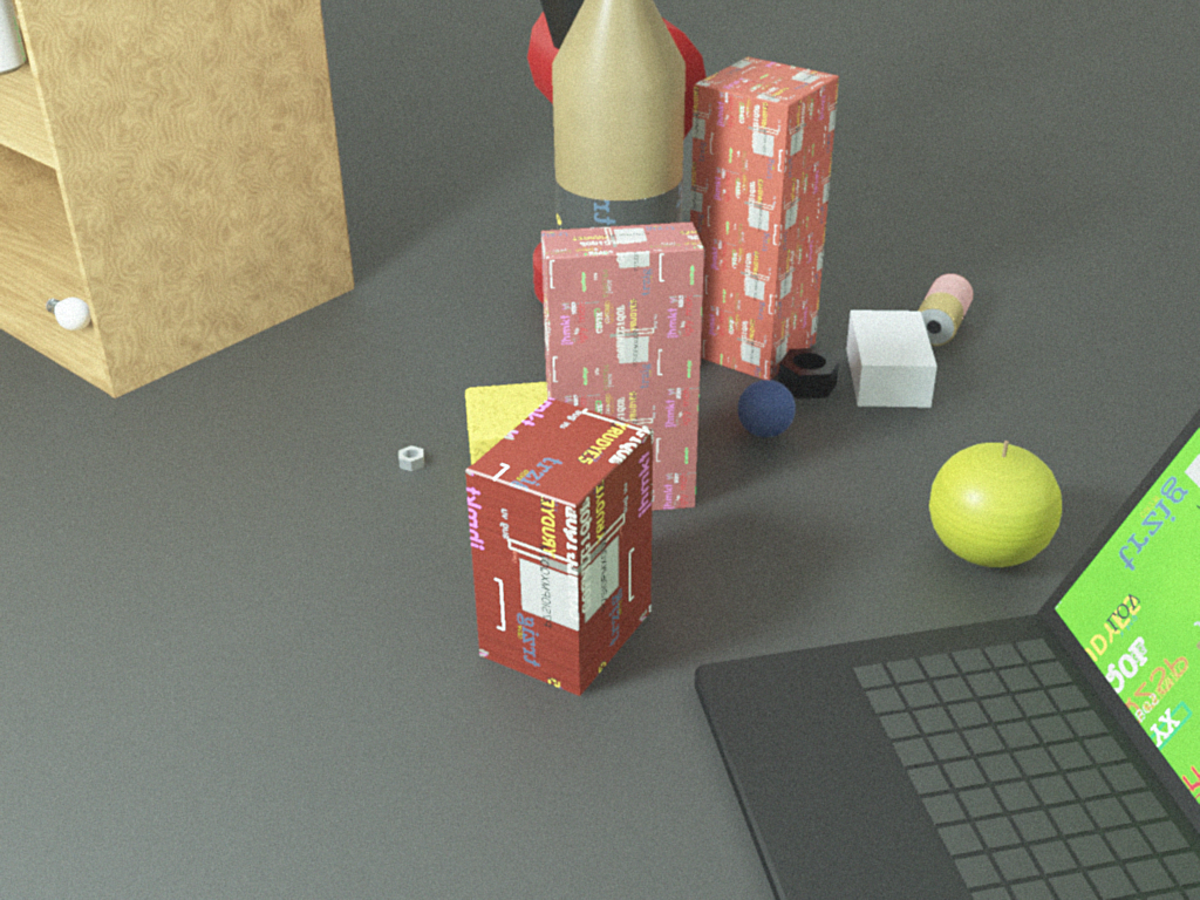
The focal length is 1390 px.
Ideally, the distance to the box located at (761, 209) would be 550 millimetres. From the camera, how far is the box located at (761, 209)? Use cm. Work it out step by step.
Physical size ≈ 22.3 cm
Endpoints: (740, 371), (768, 61)
Apparent size = √((768 − 740)² + (371 − 61)²) = 311 px
Distance from the camera = focal length × physical size / apparent size = 1390 × 22.3 / 311 = 99.7 cm
